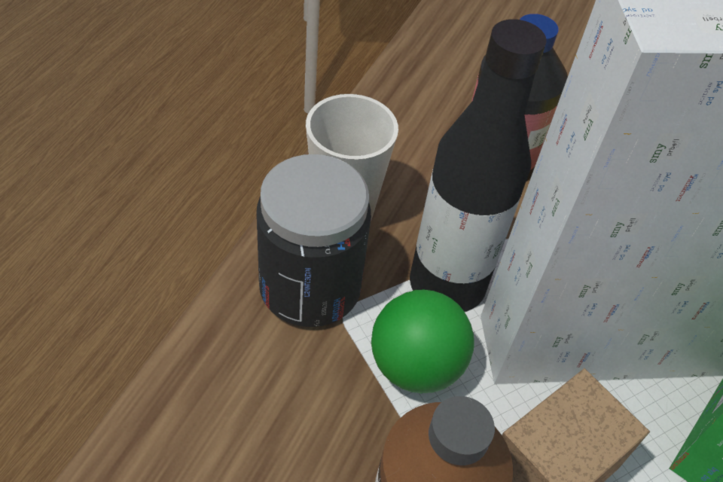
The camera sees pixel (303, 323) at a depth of 56.9 centimeters.
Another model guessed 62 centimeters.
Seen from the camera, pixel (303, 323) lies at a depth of 56.9 centimeters.
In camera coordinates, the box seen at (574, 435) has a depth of 47.9 centimeters.
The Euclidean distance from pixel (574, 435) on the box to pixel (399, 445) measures 12.9 centimeters.
